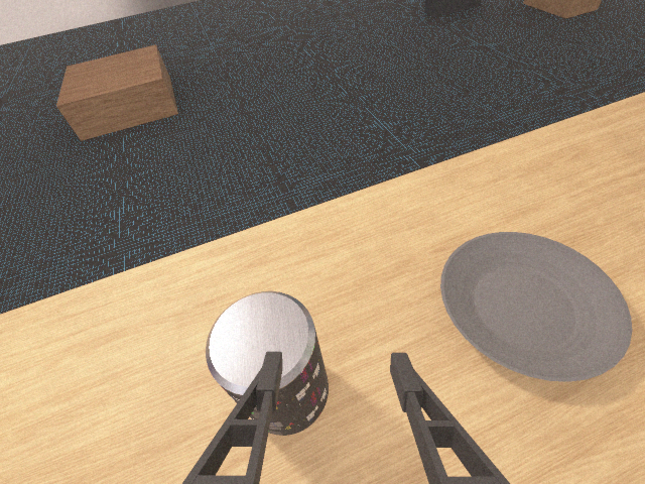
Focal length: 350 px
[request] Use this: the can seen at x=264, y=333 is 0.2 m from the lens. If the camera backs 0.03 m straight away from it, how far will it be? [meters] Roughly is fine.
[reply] 0.23 m
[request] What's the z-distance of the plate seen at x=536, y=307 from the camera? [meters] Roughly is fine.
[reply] around 0.29 m
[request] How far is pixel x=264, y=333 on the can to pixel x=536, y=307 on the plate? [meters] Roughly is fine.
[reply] around 0.23 m
